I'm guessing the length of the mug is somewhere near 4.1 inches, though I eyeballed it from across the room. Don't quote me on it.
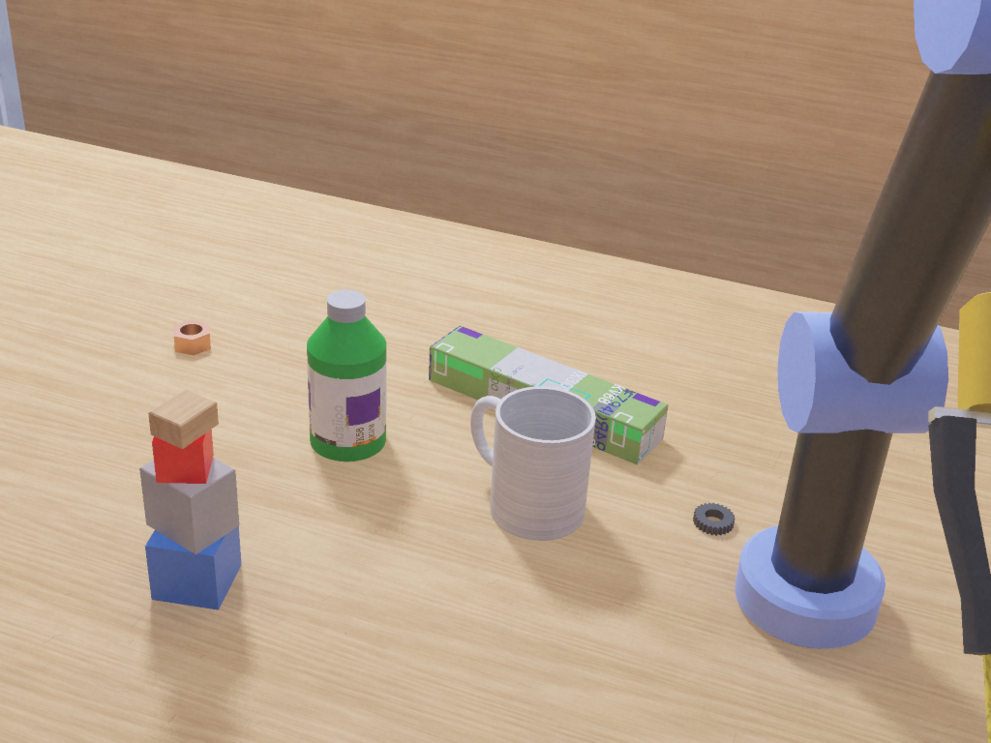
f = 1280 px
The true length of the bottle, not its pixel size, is 5.6 inches.
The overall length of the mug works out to 4.6 inches.
